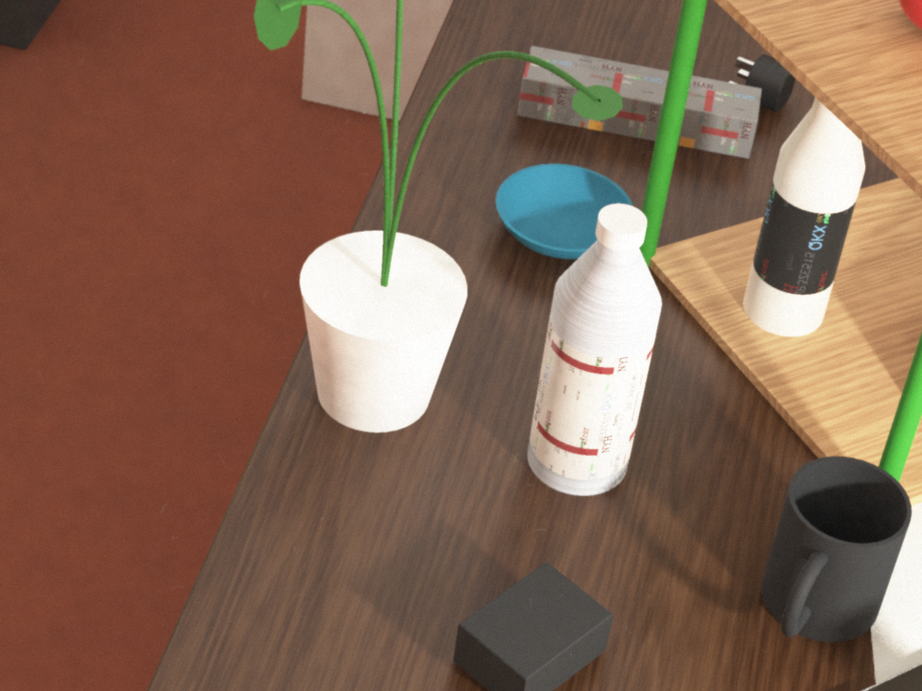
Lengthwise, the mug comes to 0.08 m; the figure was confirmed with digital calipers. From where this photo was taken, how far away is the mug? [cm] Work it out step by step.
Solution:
Real size = 8.0 cm (as stated)
Edges: (811, 638), (862, 460)
Apparent size = √((862 - 811)² + (638 - 460)²) = 185 px
Focal length ≈ 2140 px
Depth = focal length × real size / apparent size = 2140 × 8.0 / 185 = 92.5 cm
